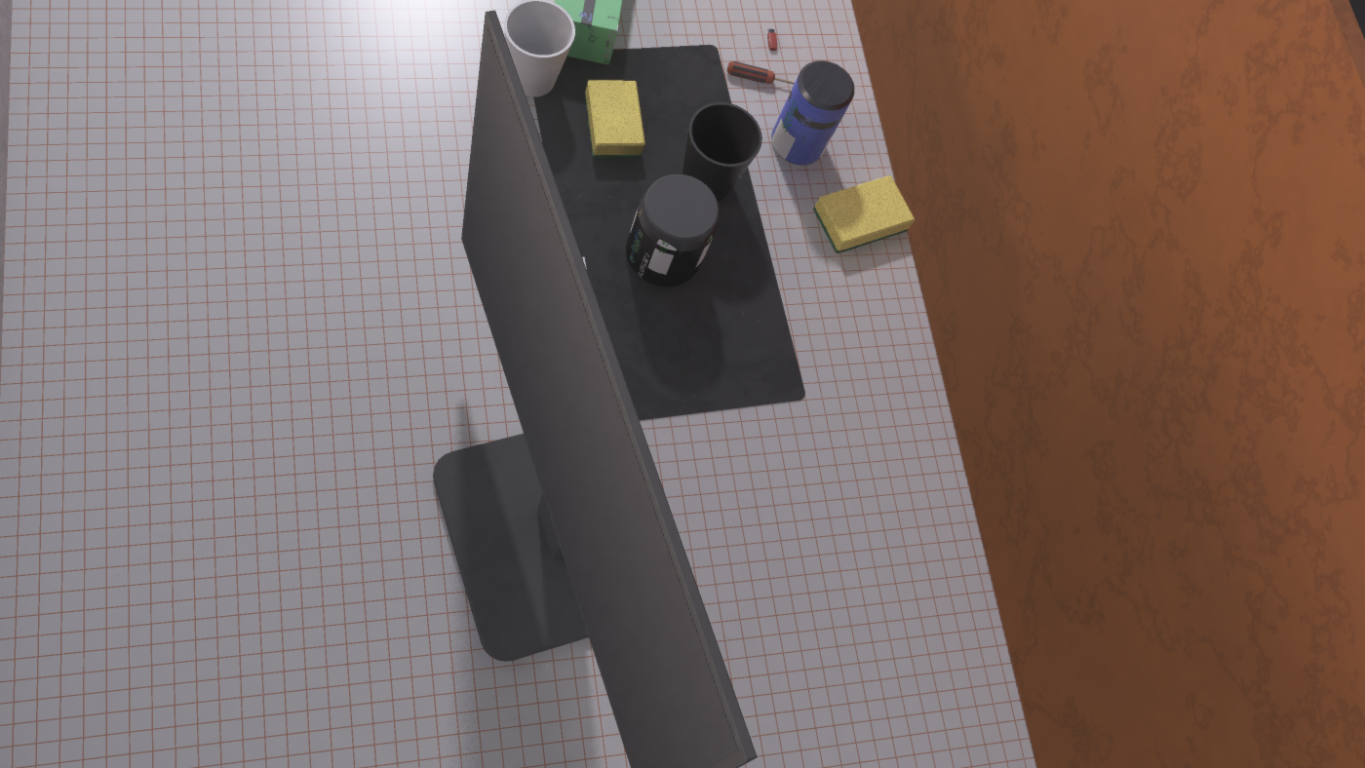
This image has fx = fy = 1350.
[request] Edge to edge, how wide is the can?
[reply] 6.3 cm
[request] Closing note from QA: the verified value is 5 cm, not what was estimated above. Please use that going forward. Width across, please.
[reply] 5 cm
